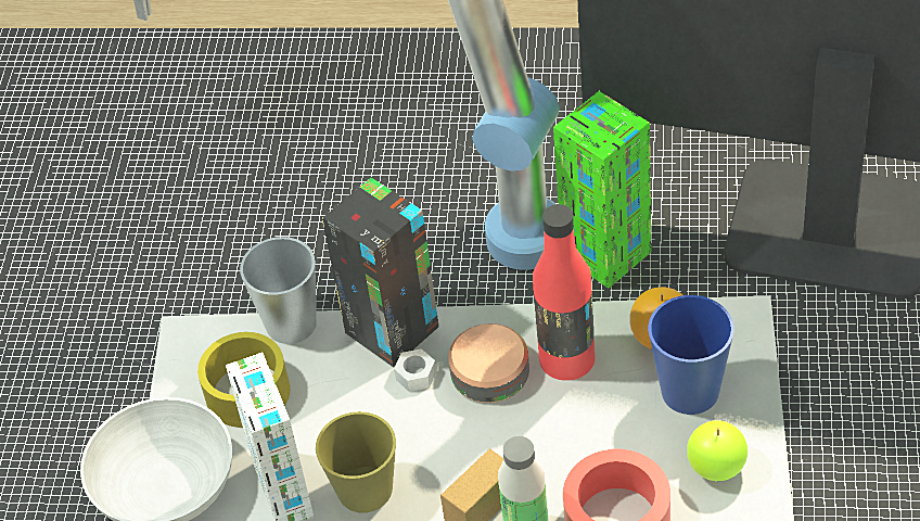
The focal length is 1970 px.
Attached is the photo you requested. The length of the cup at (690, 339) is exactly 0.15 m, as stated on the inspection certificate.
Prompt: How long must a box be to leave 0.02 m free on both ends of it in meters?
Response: 0.19 m

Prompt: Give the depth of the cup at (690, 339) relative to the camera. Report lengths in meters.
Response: ~2.47 m

